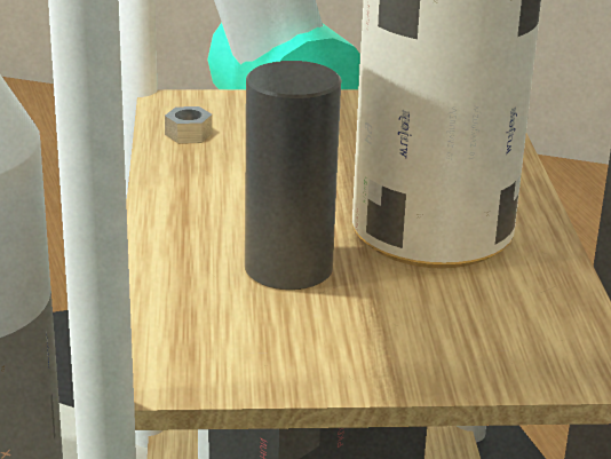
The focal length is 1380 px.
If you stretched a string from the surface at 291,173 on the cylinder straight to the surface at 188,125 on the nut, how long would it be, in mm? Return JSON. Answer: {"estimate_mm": 144}
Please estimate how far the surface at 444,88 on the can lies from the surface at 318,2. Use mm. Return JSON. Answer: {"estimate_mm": 2428}
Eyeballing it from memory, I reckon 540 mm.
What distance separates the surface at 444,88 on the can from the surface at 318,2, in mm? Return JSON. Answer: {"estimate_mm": 2428}
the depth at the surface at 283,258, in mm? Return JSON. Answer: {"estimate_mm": 515}
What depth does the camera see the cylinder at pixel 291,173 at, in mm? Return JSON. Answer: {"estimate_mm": 498}
